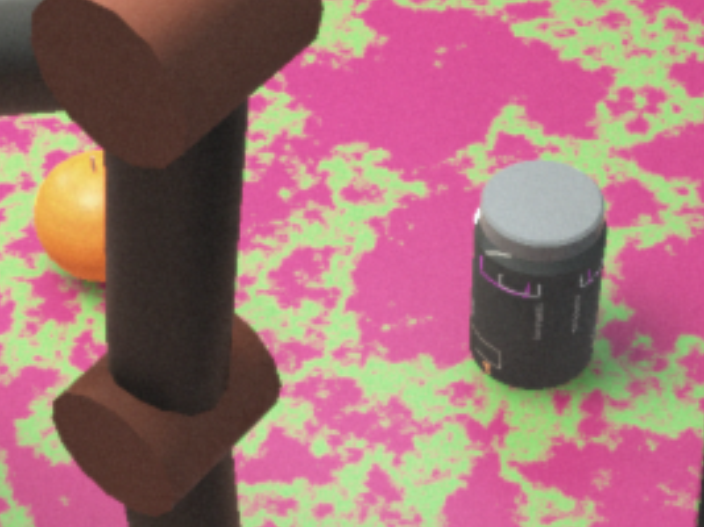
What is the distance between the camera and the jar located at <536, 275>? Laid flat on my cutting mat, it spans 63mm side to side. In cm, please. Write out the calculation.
True span ≈ 6.3 cm (your figure)
Endpoints: (471, 272), (601, 278)
Apparent span = √((601 − 471)² + (278 − 272)²) = 130 px
Focal length ≈ 1920 px
Depth = focal length × true span ÷ apparent span = 1920 × 6.3 ÷ 130 = 93.0 cm
